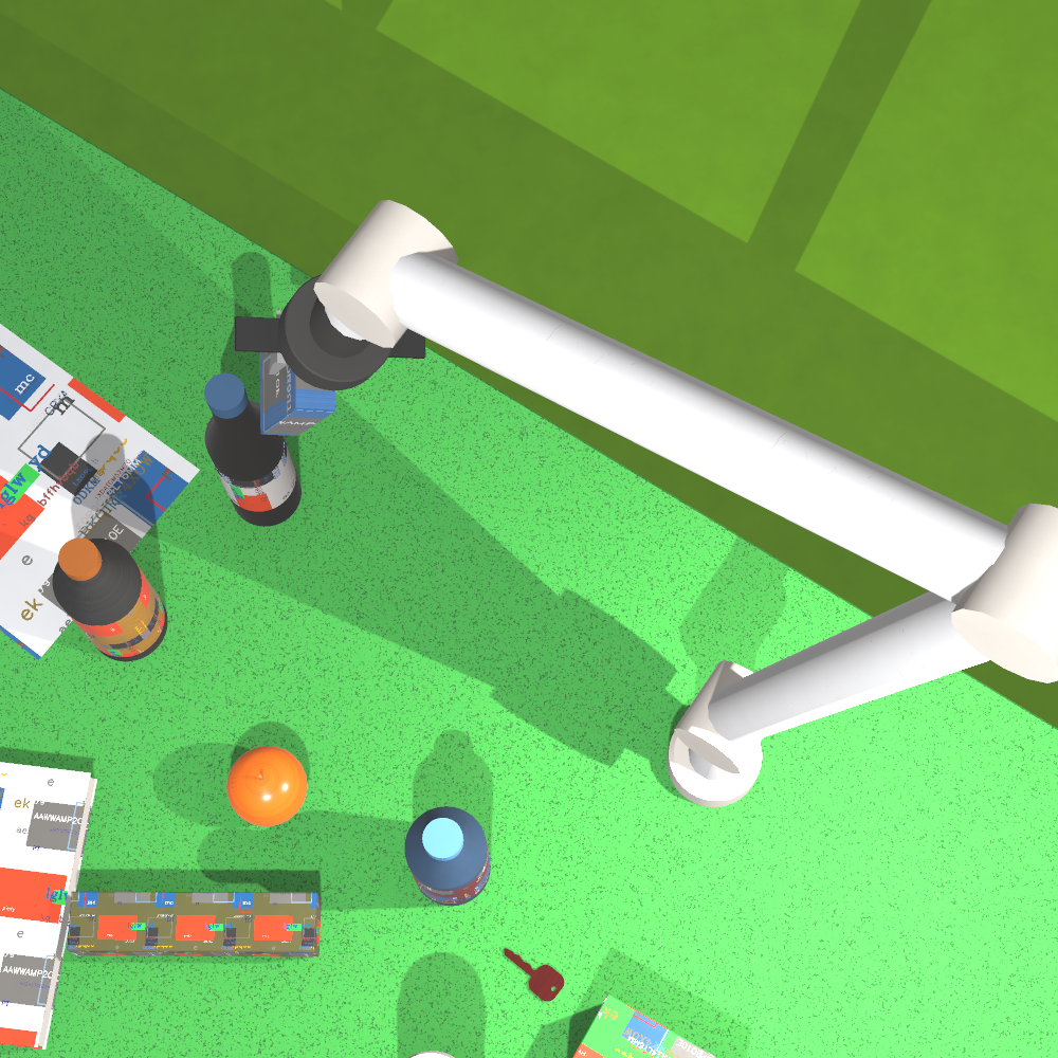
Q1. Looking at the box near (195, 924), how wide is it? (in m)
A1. 0.05 metres

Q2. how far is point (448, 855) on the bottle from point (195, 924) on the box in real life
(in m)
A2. 0.23 metres

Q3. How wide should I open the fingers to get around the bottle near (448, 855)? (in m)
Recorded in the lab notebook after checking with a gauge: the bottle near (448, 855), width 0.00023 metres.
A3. About 0.06 metres, going by the photo. Is 0.00023 metres a typo?

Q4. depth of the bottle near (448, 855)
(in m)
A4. 1.48 metres

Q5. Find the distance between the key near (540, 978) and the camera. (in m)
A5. 1.58 metres

